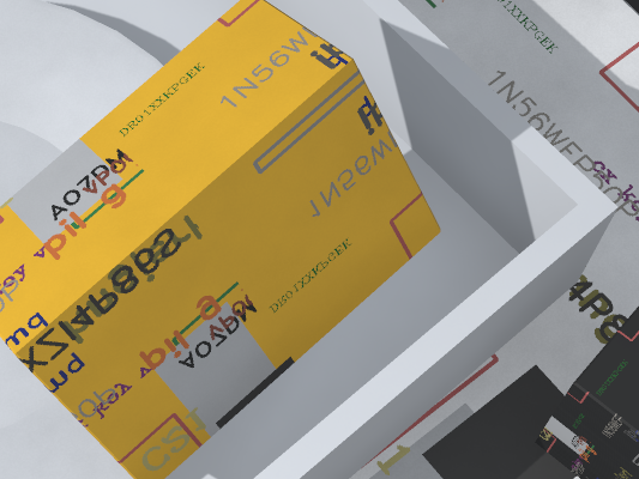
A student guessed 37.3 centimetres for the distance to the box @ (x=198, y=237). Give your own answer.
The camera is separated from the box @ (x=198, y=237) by 50.5 centimetres.
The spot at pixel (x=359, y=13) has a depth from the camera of 61.2 centimetres.
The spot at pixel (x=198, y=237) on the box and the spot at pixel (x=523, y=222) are 16.6 centimetres apart.
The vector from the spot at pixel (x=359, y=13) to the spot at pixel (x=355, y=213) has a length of 10.6 centimetres.
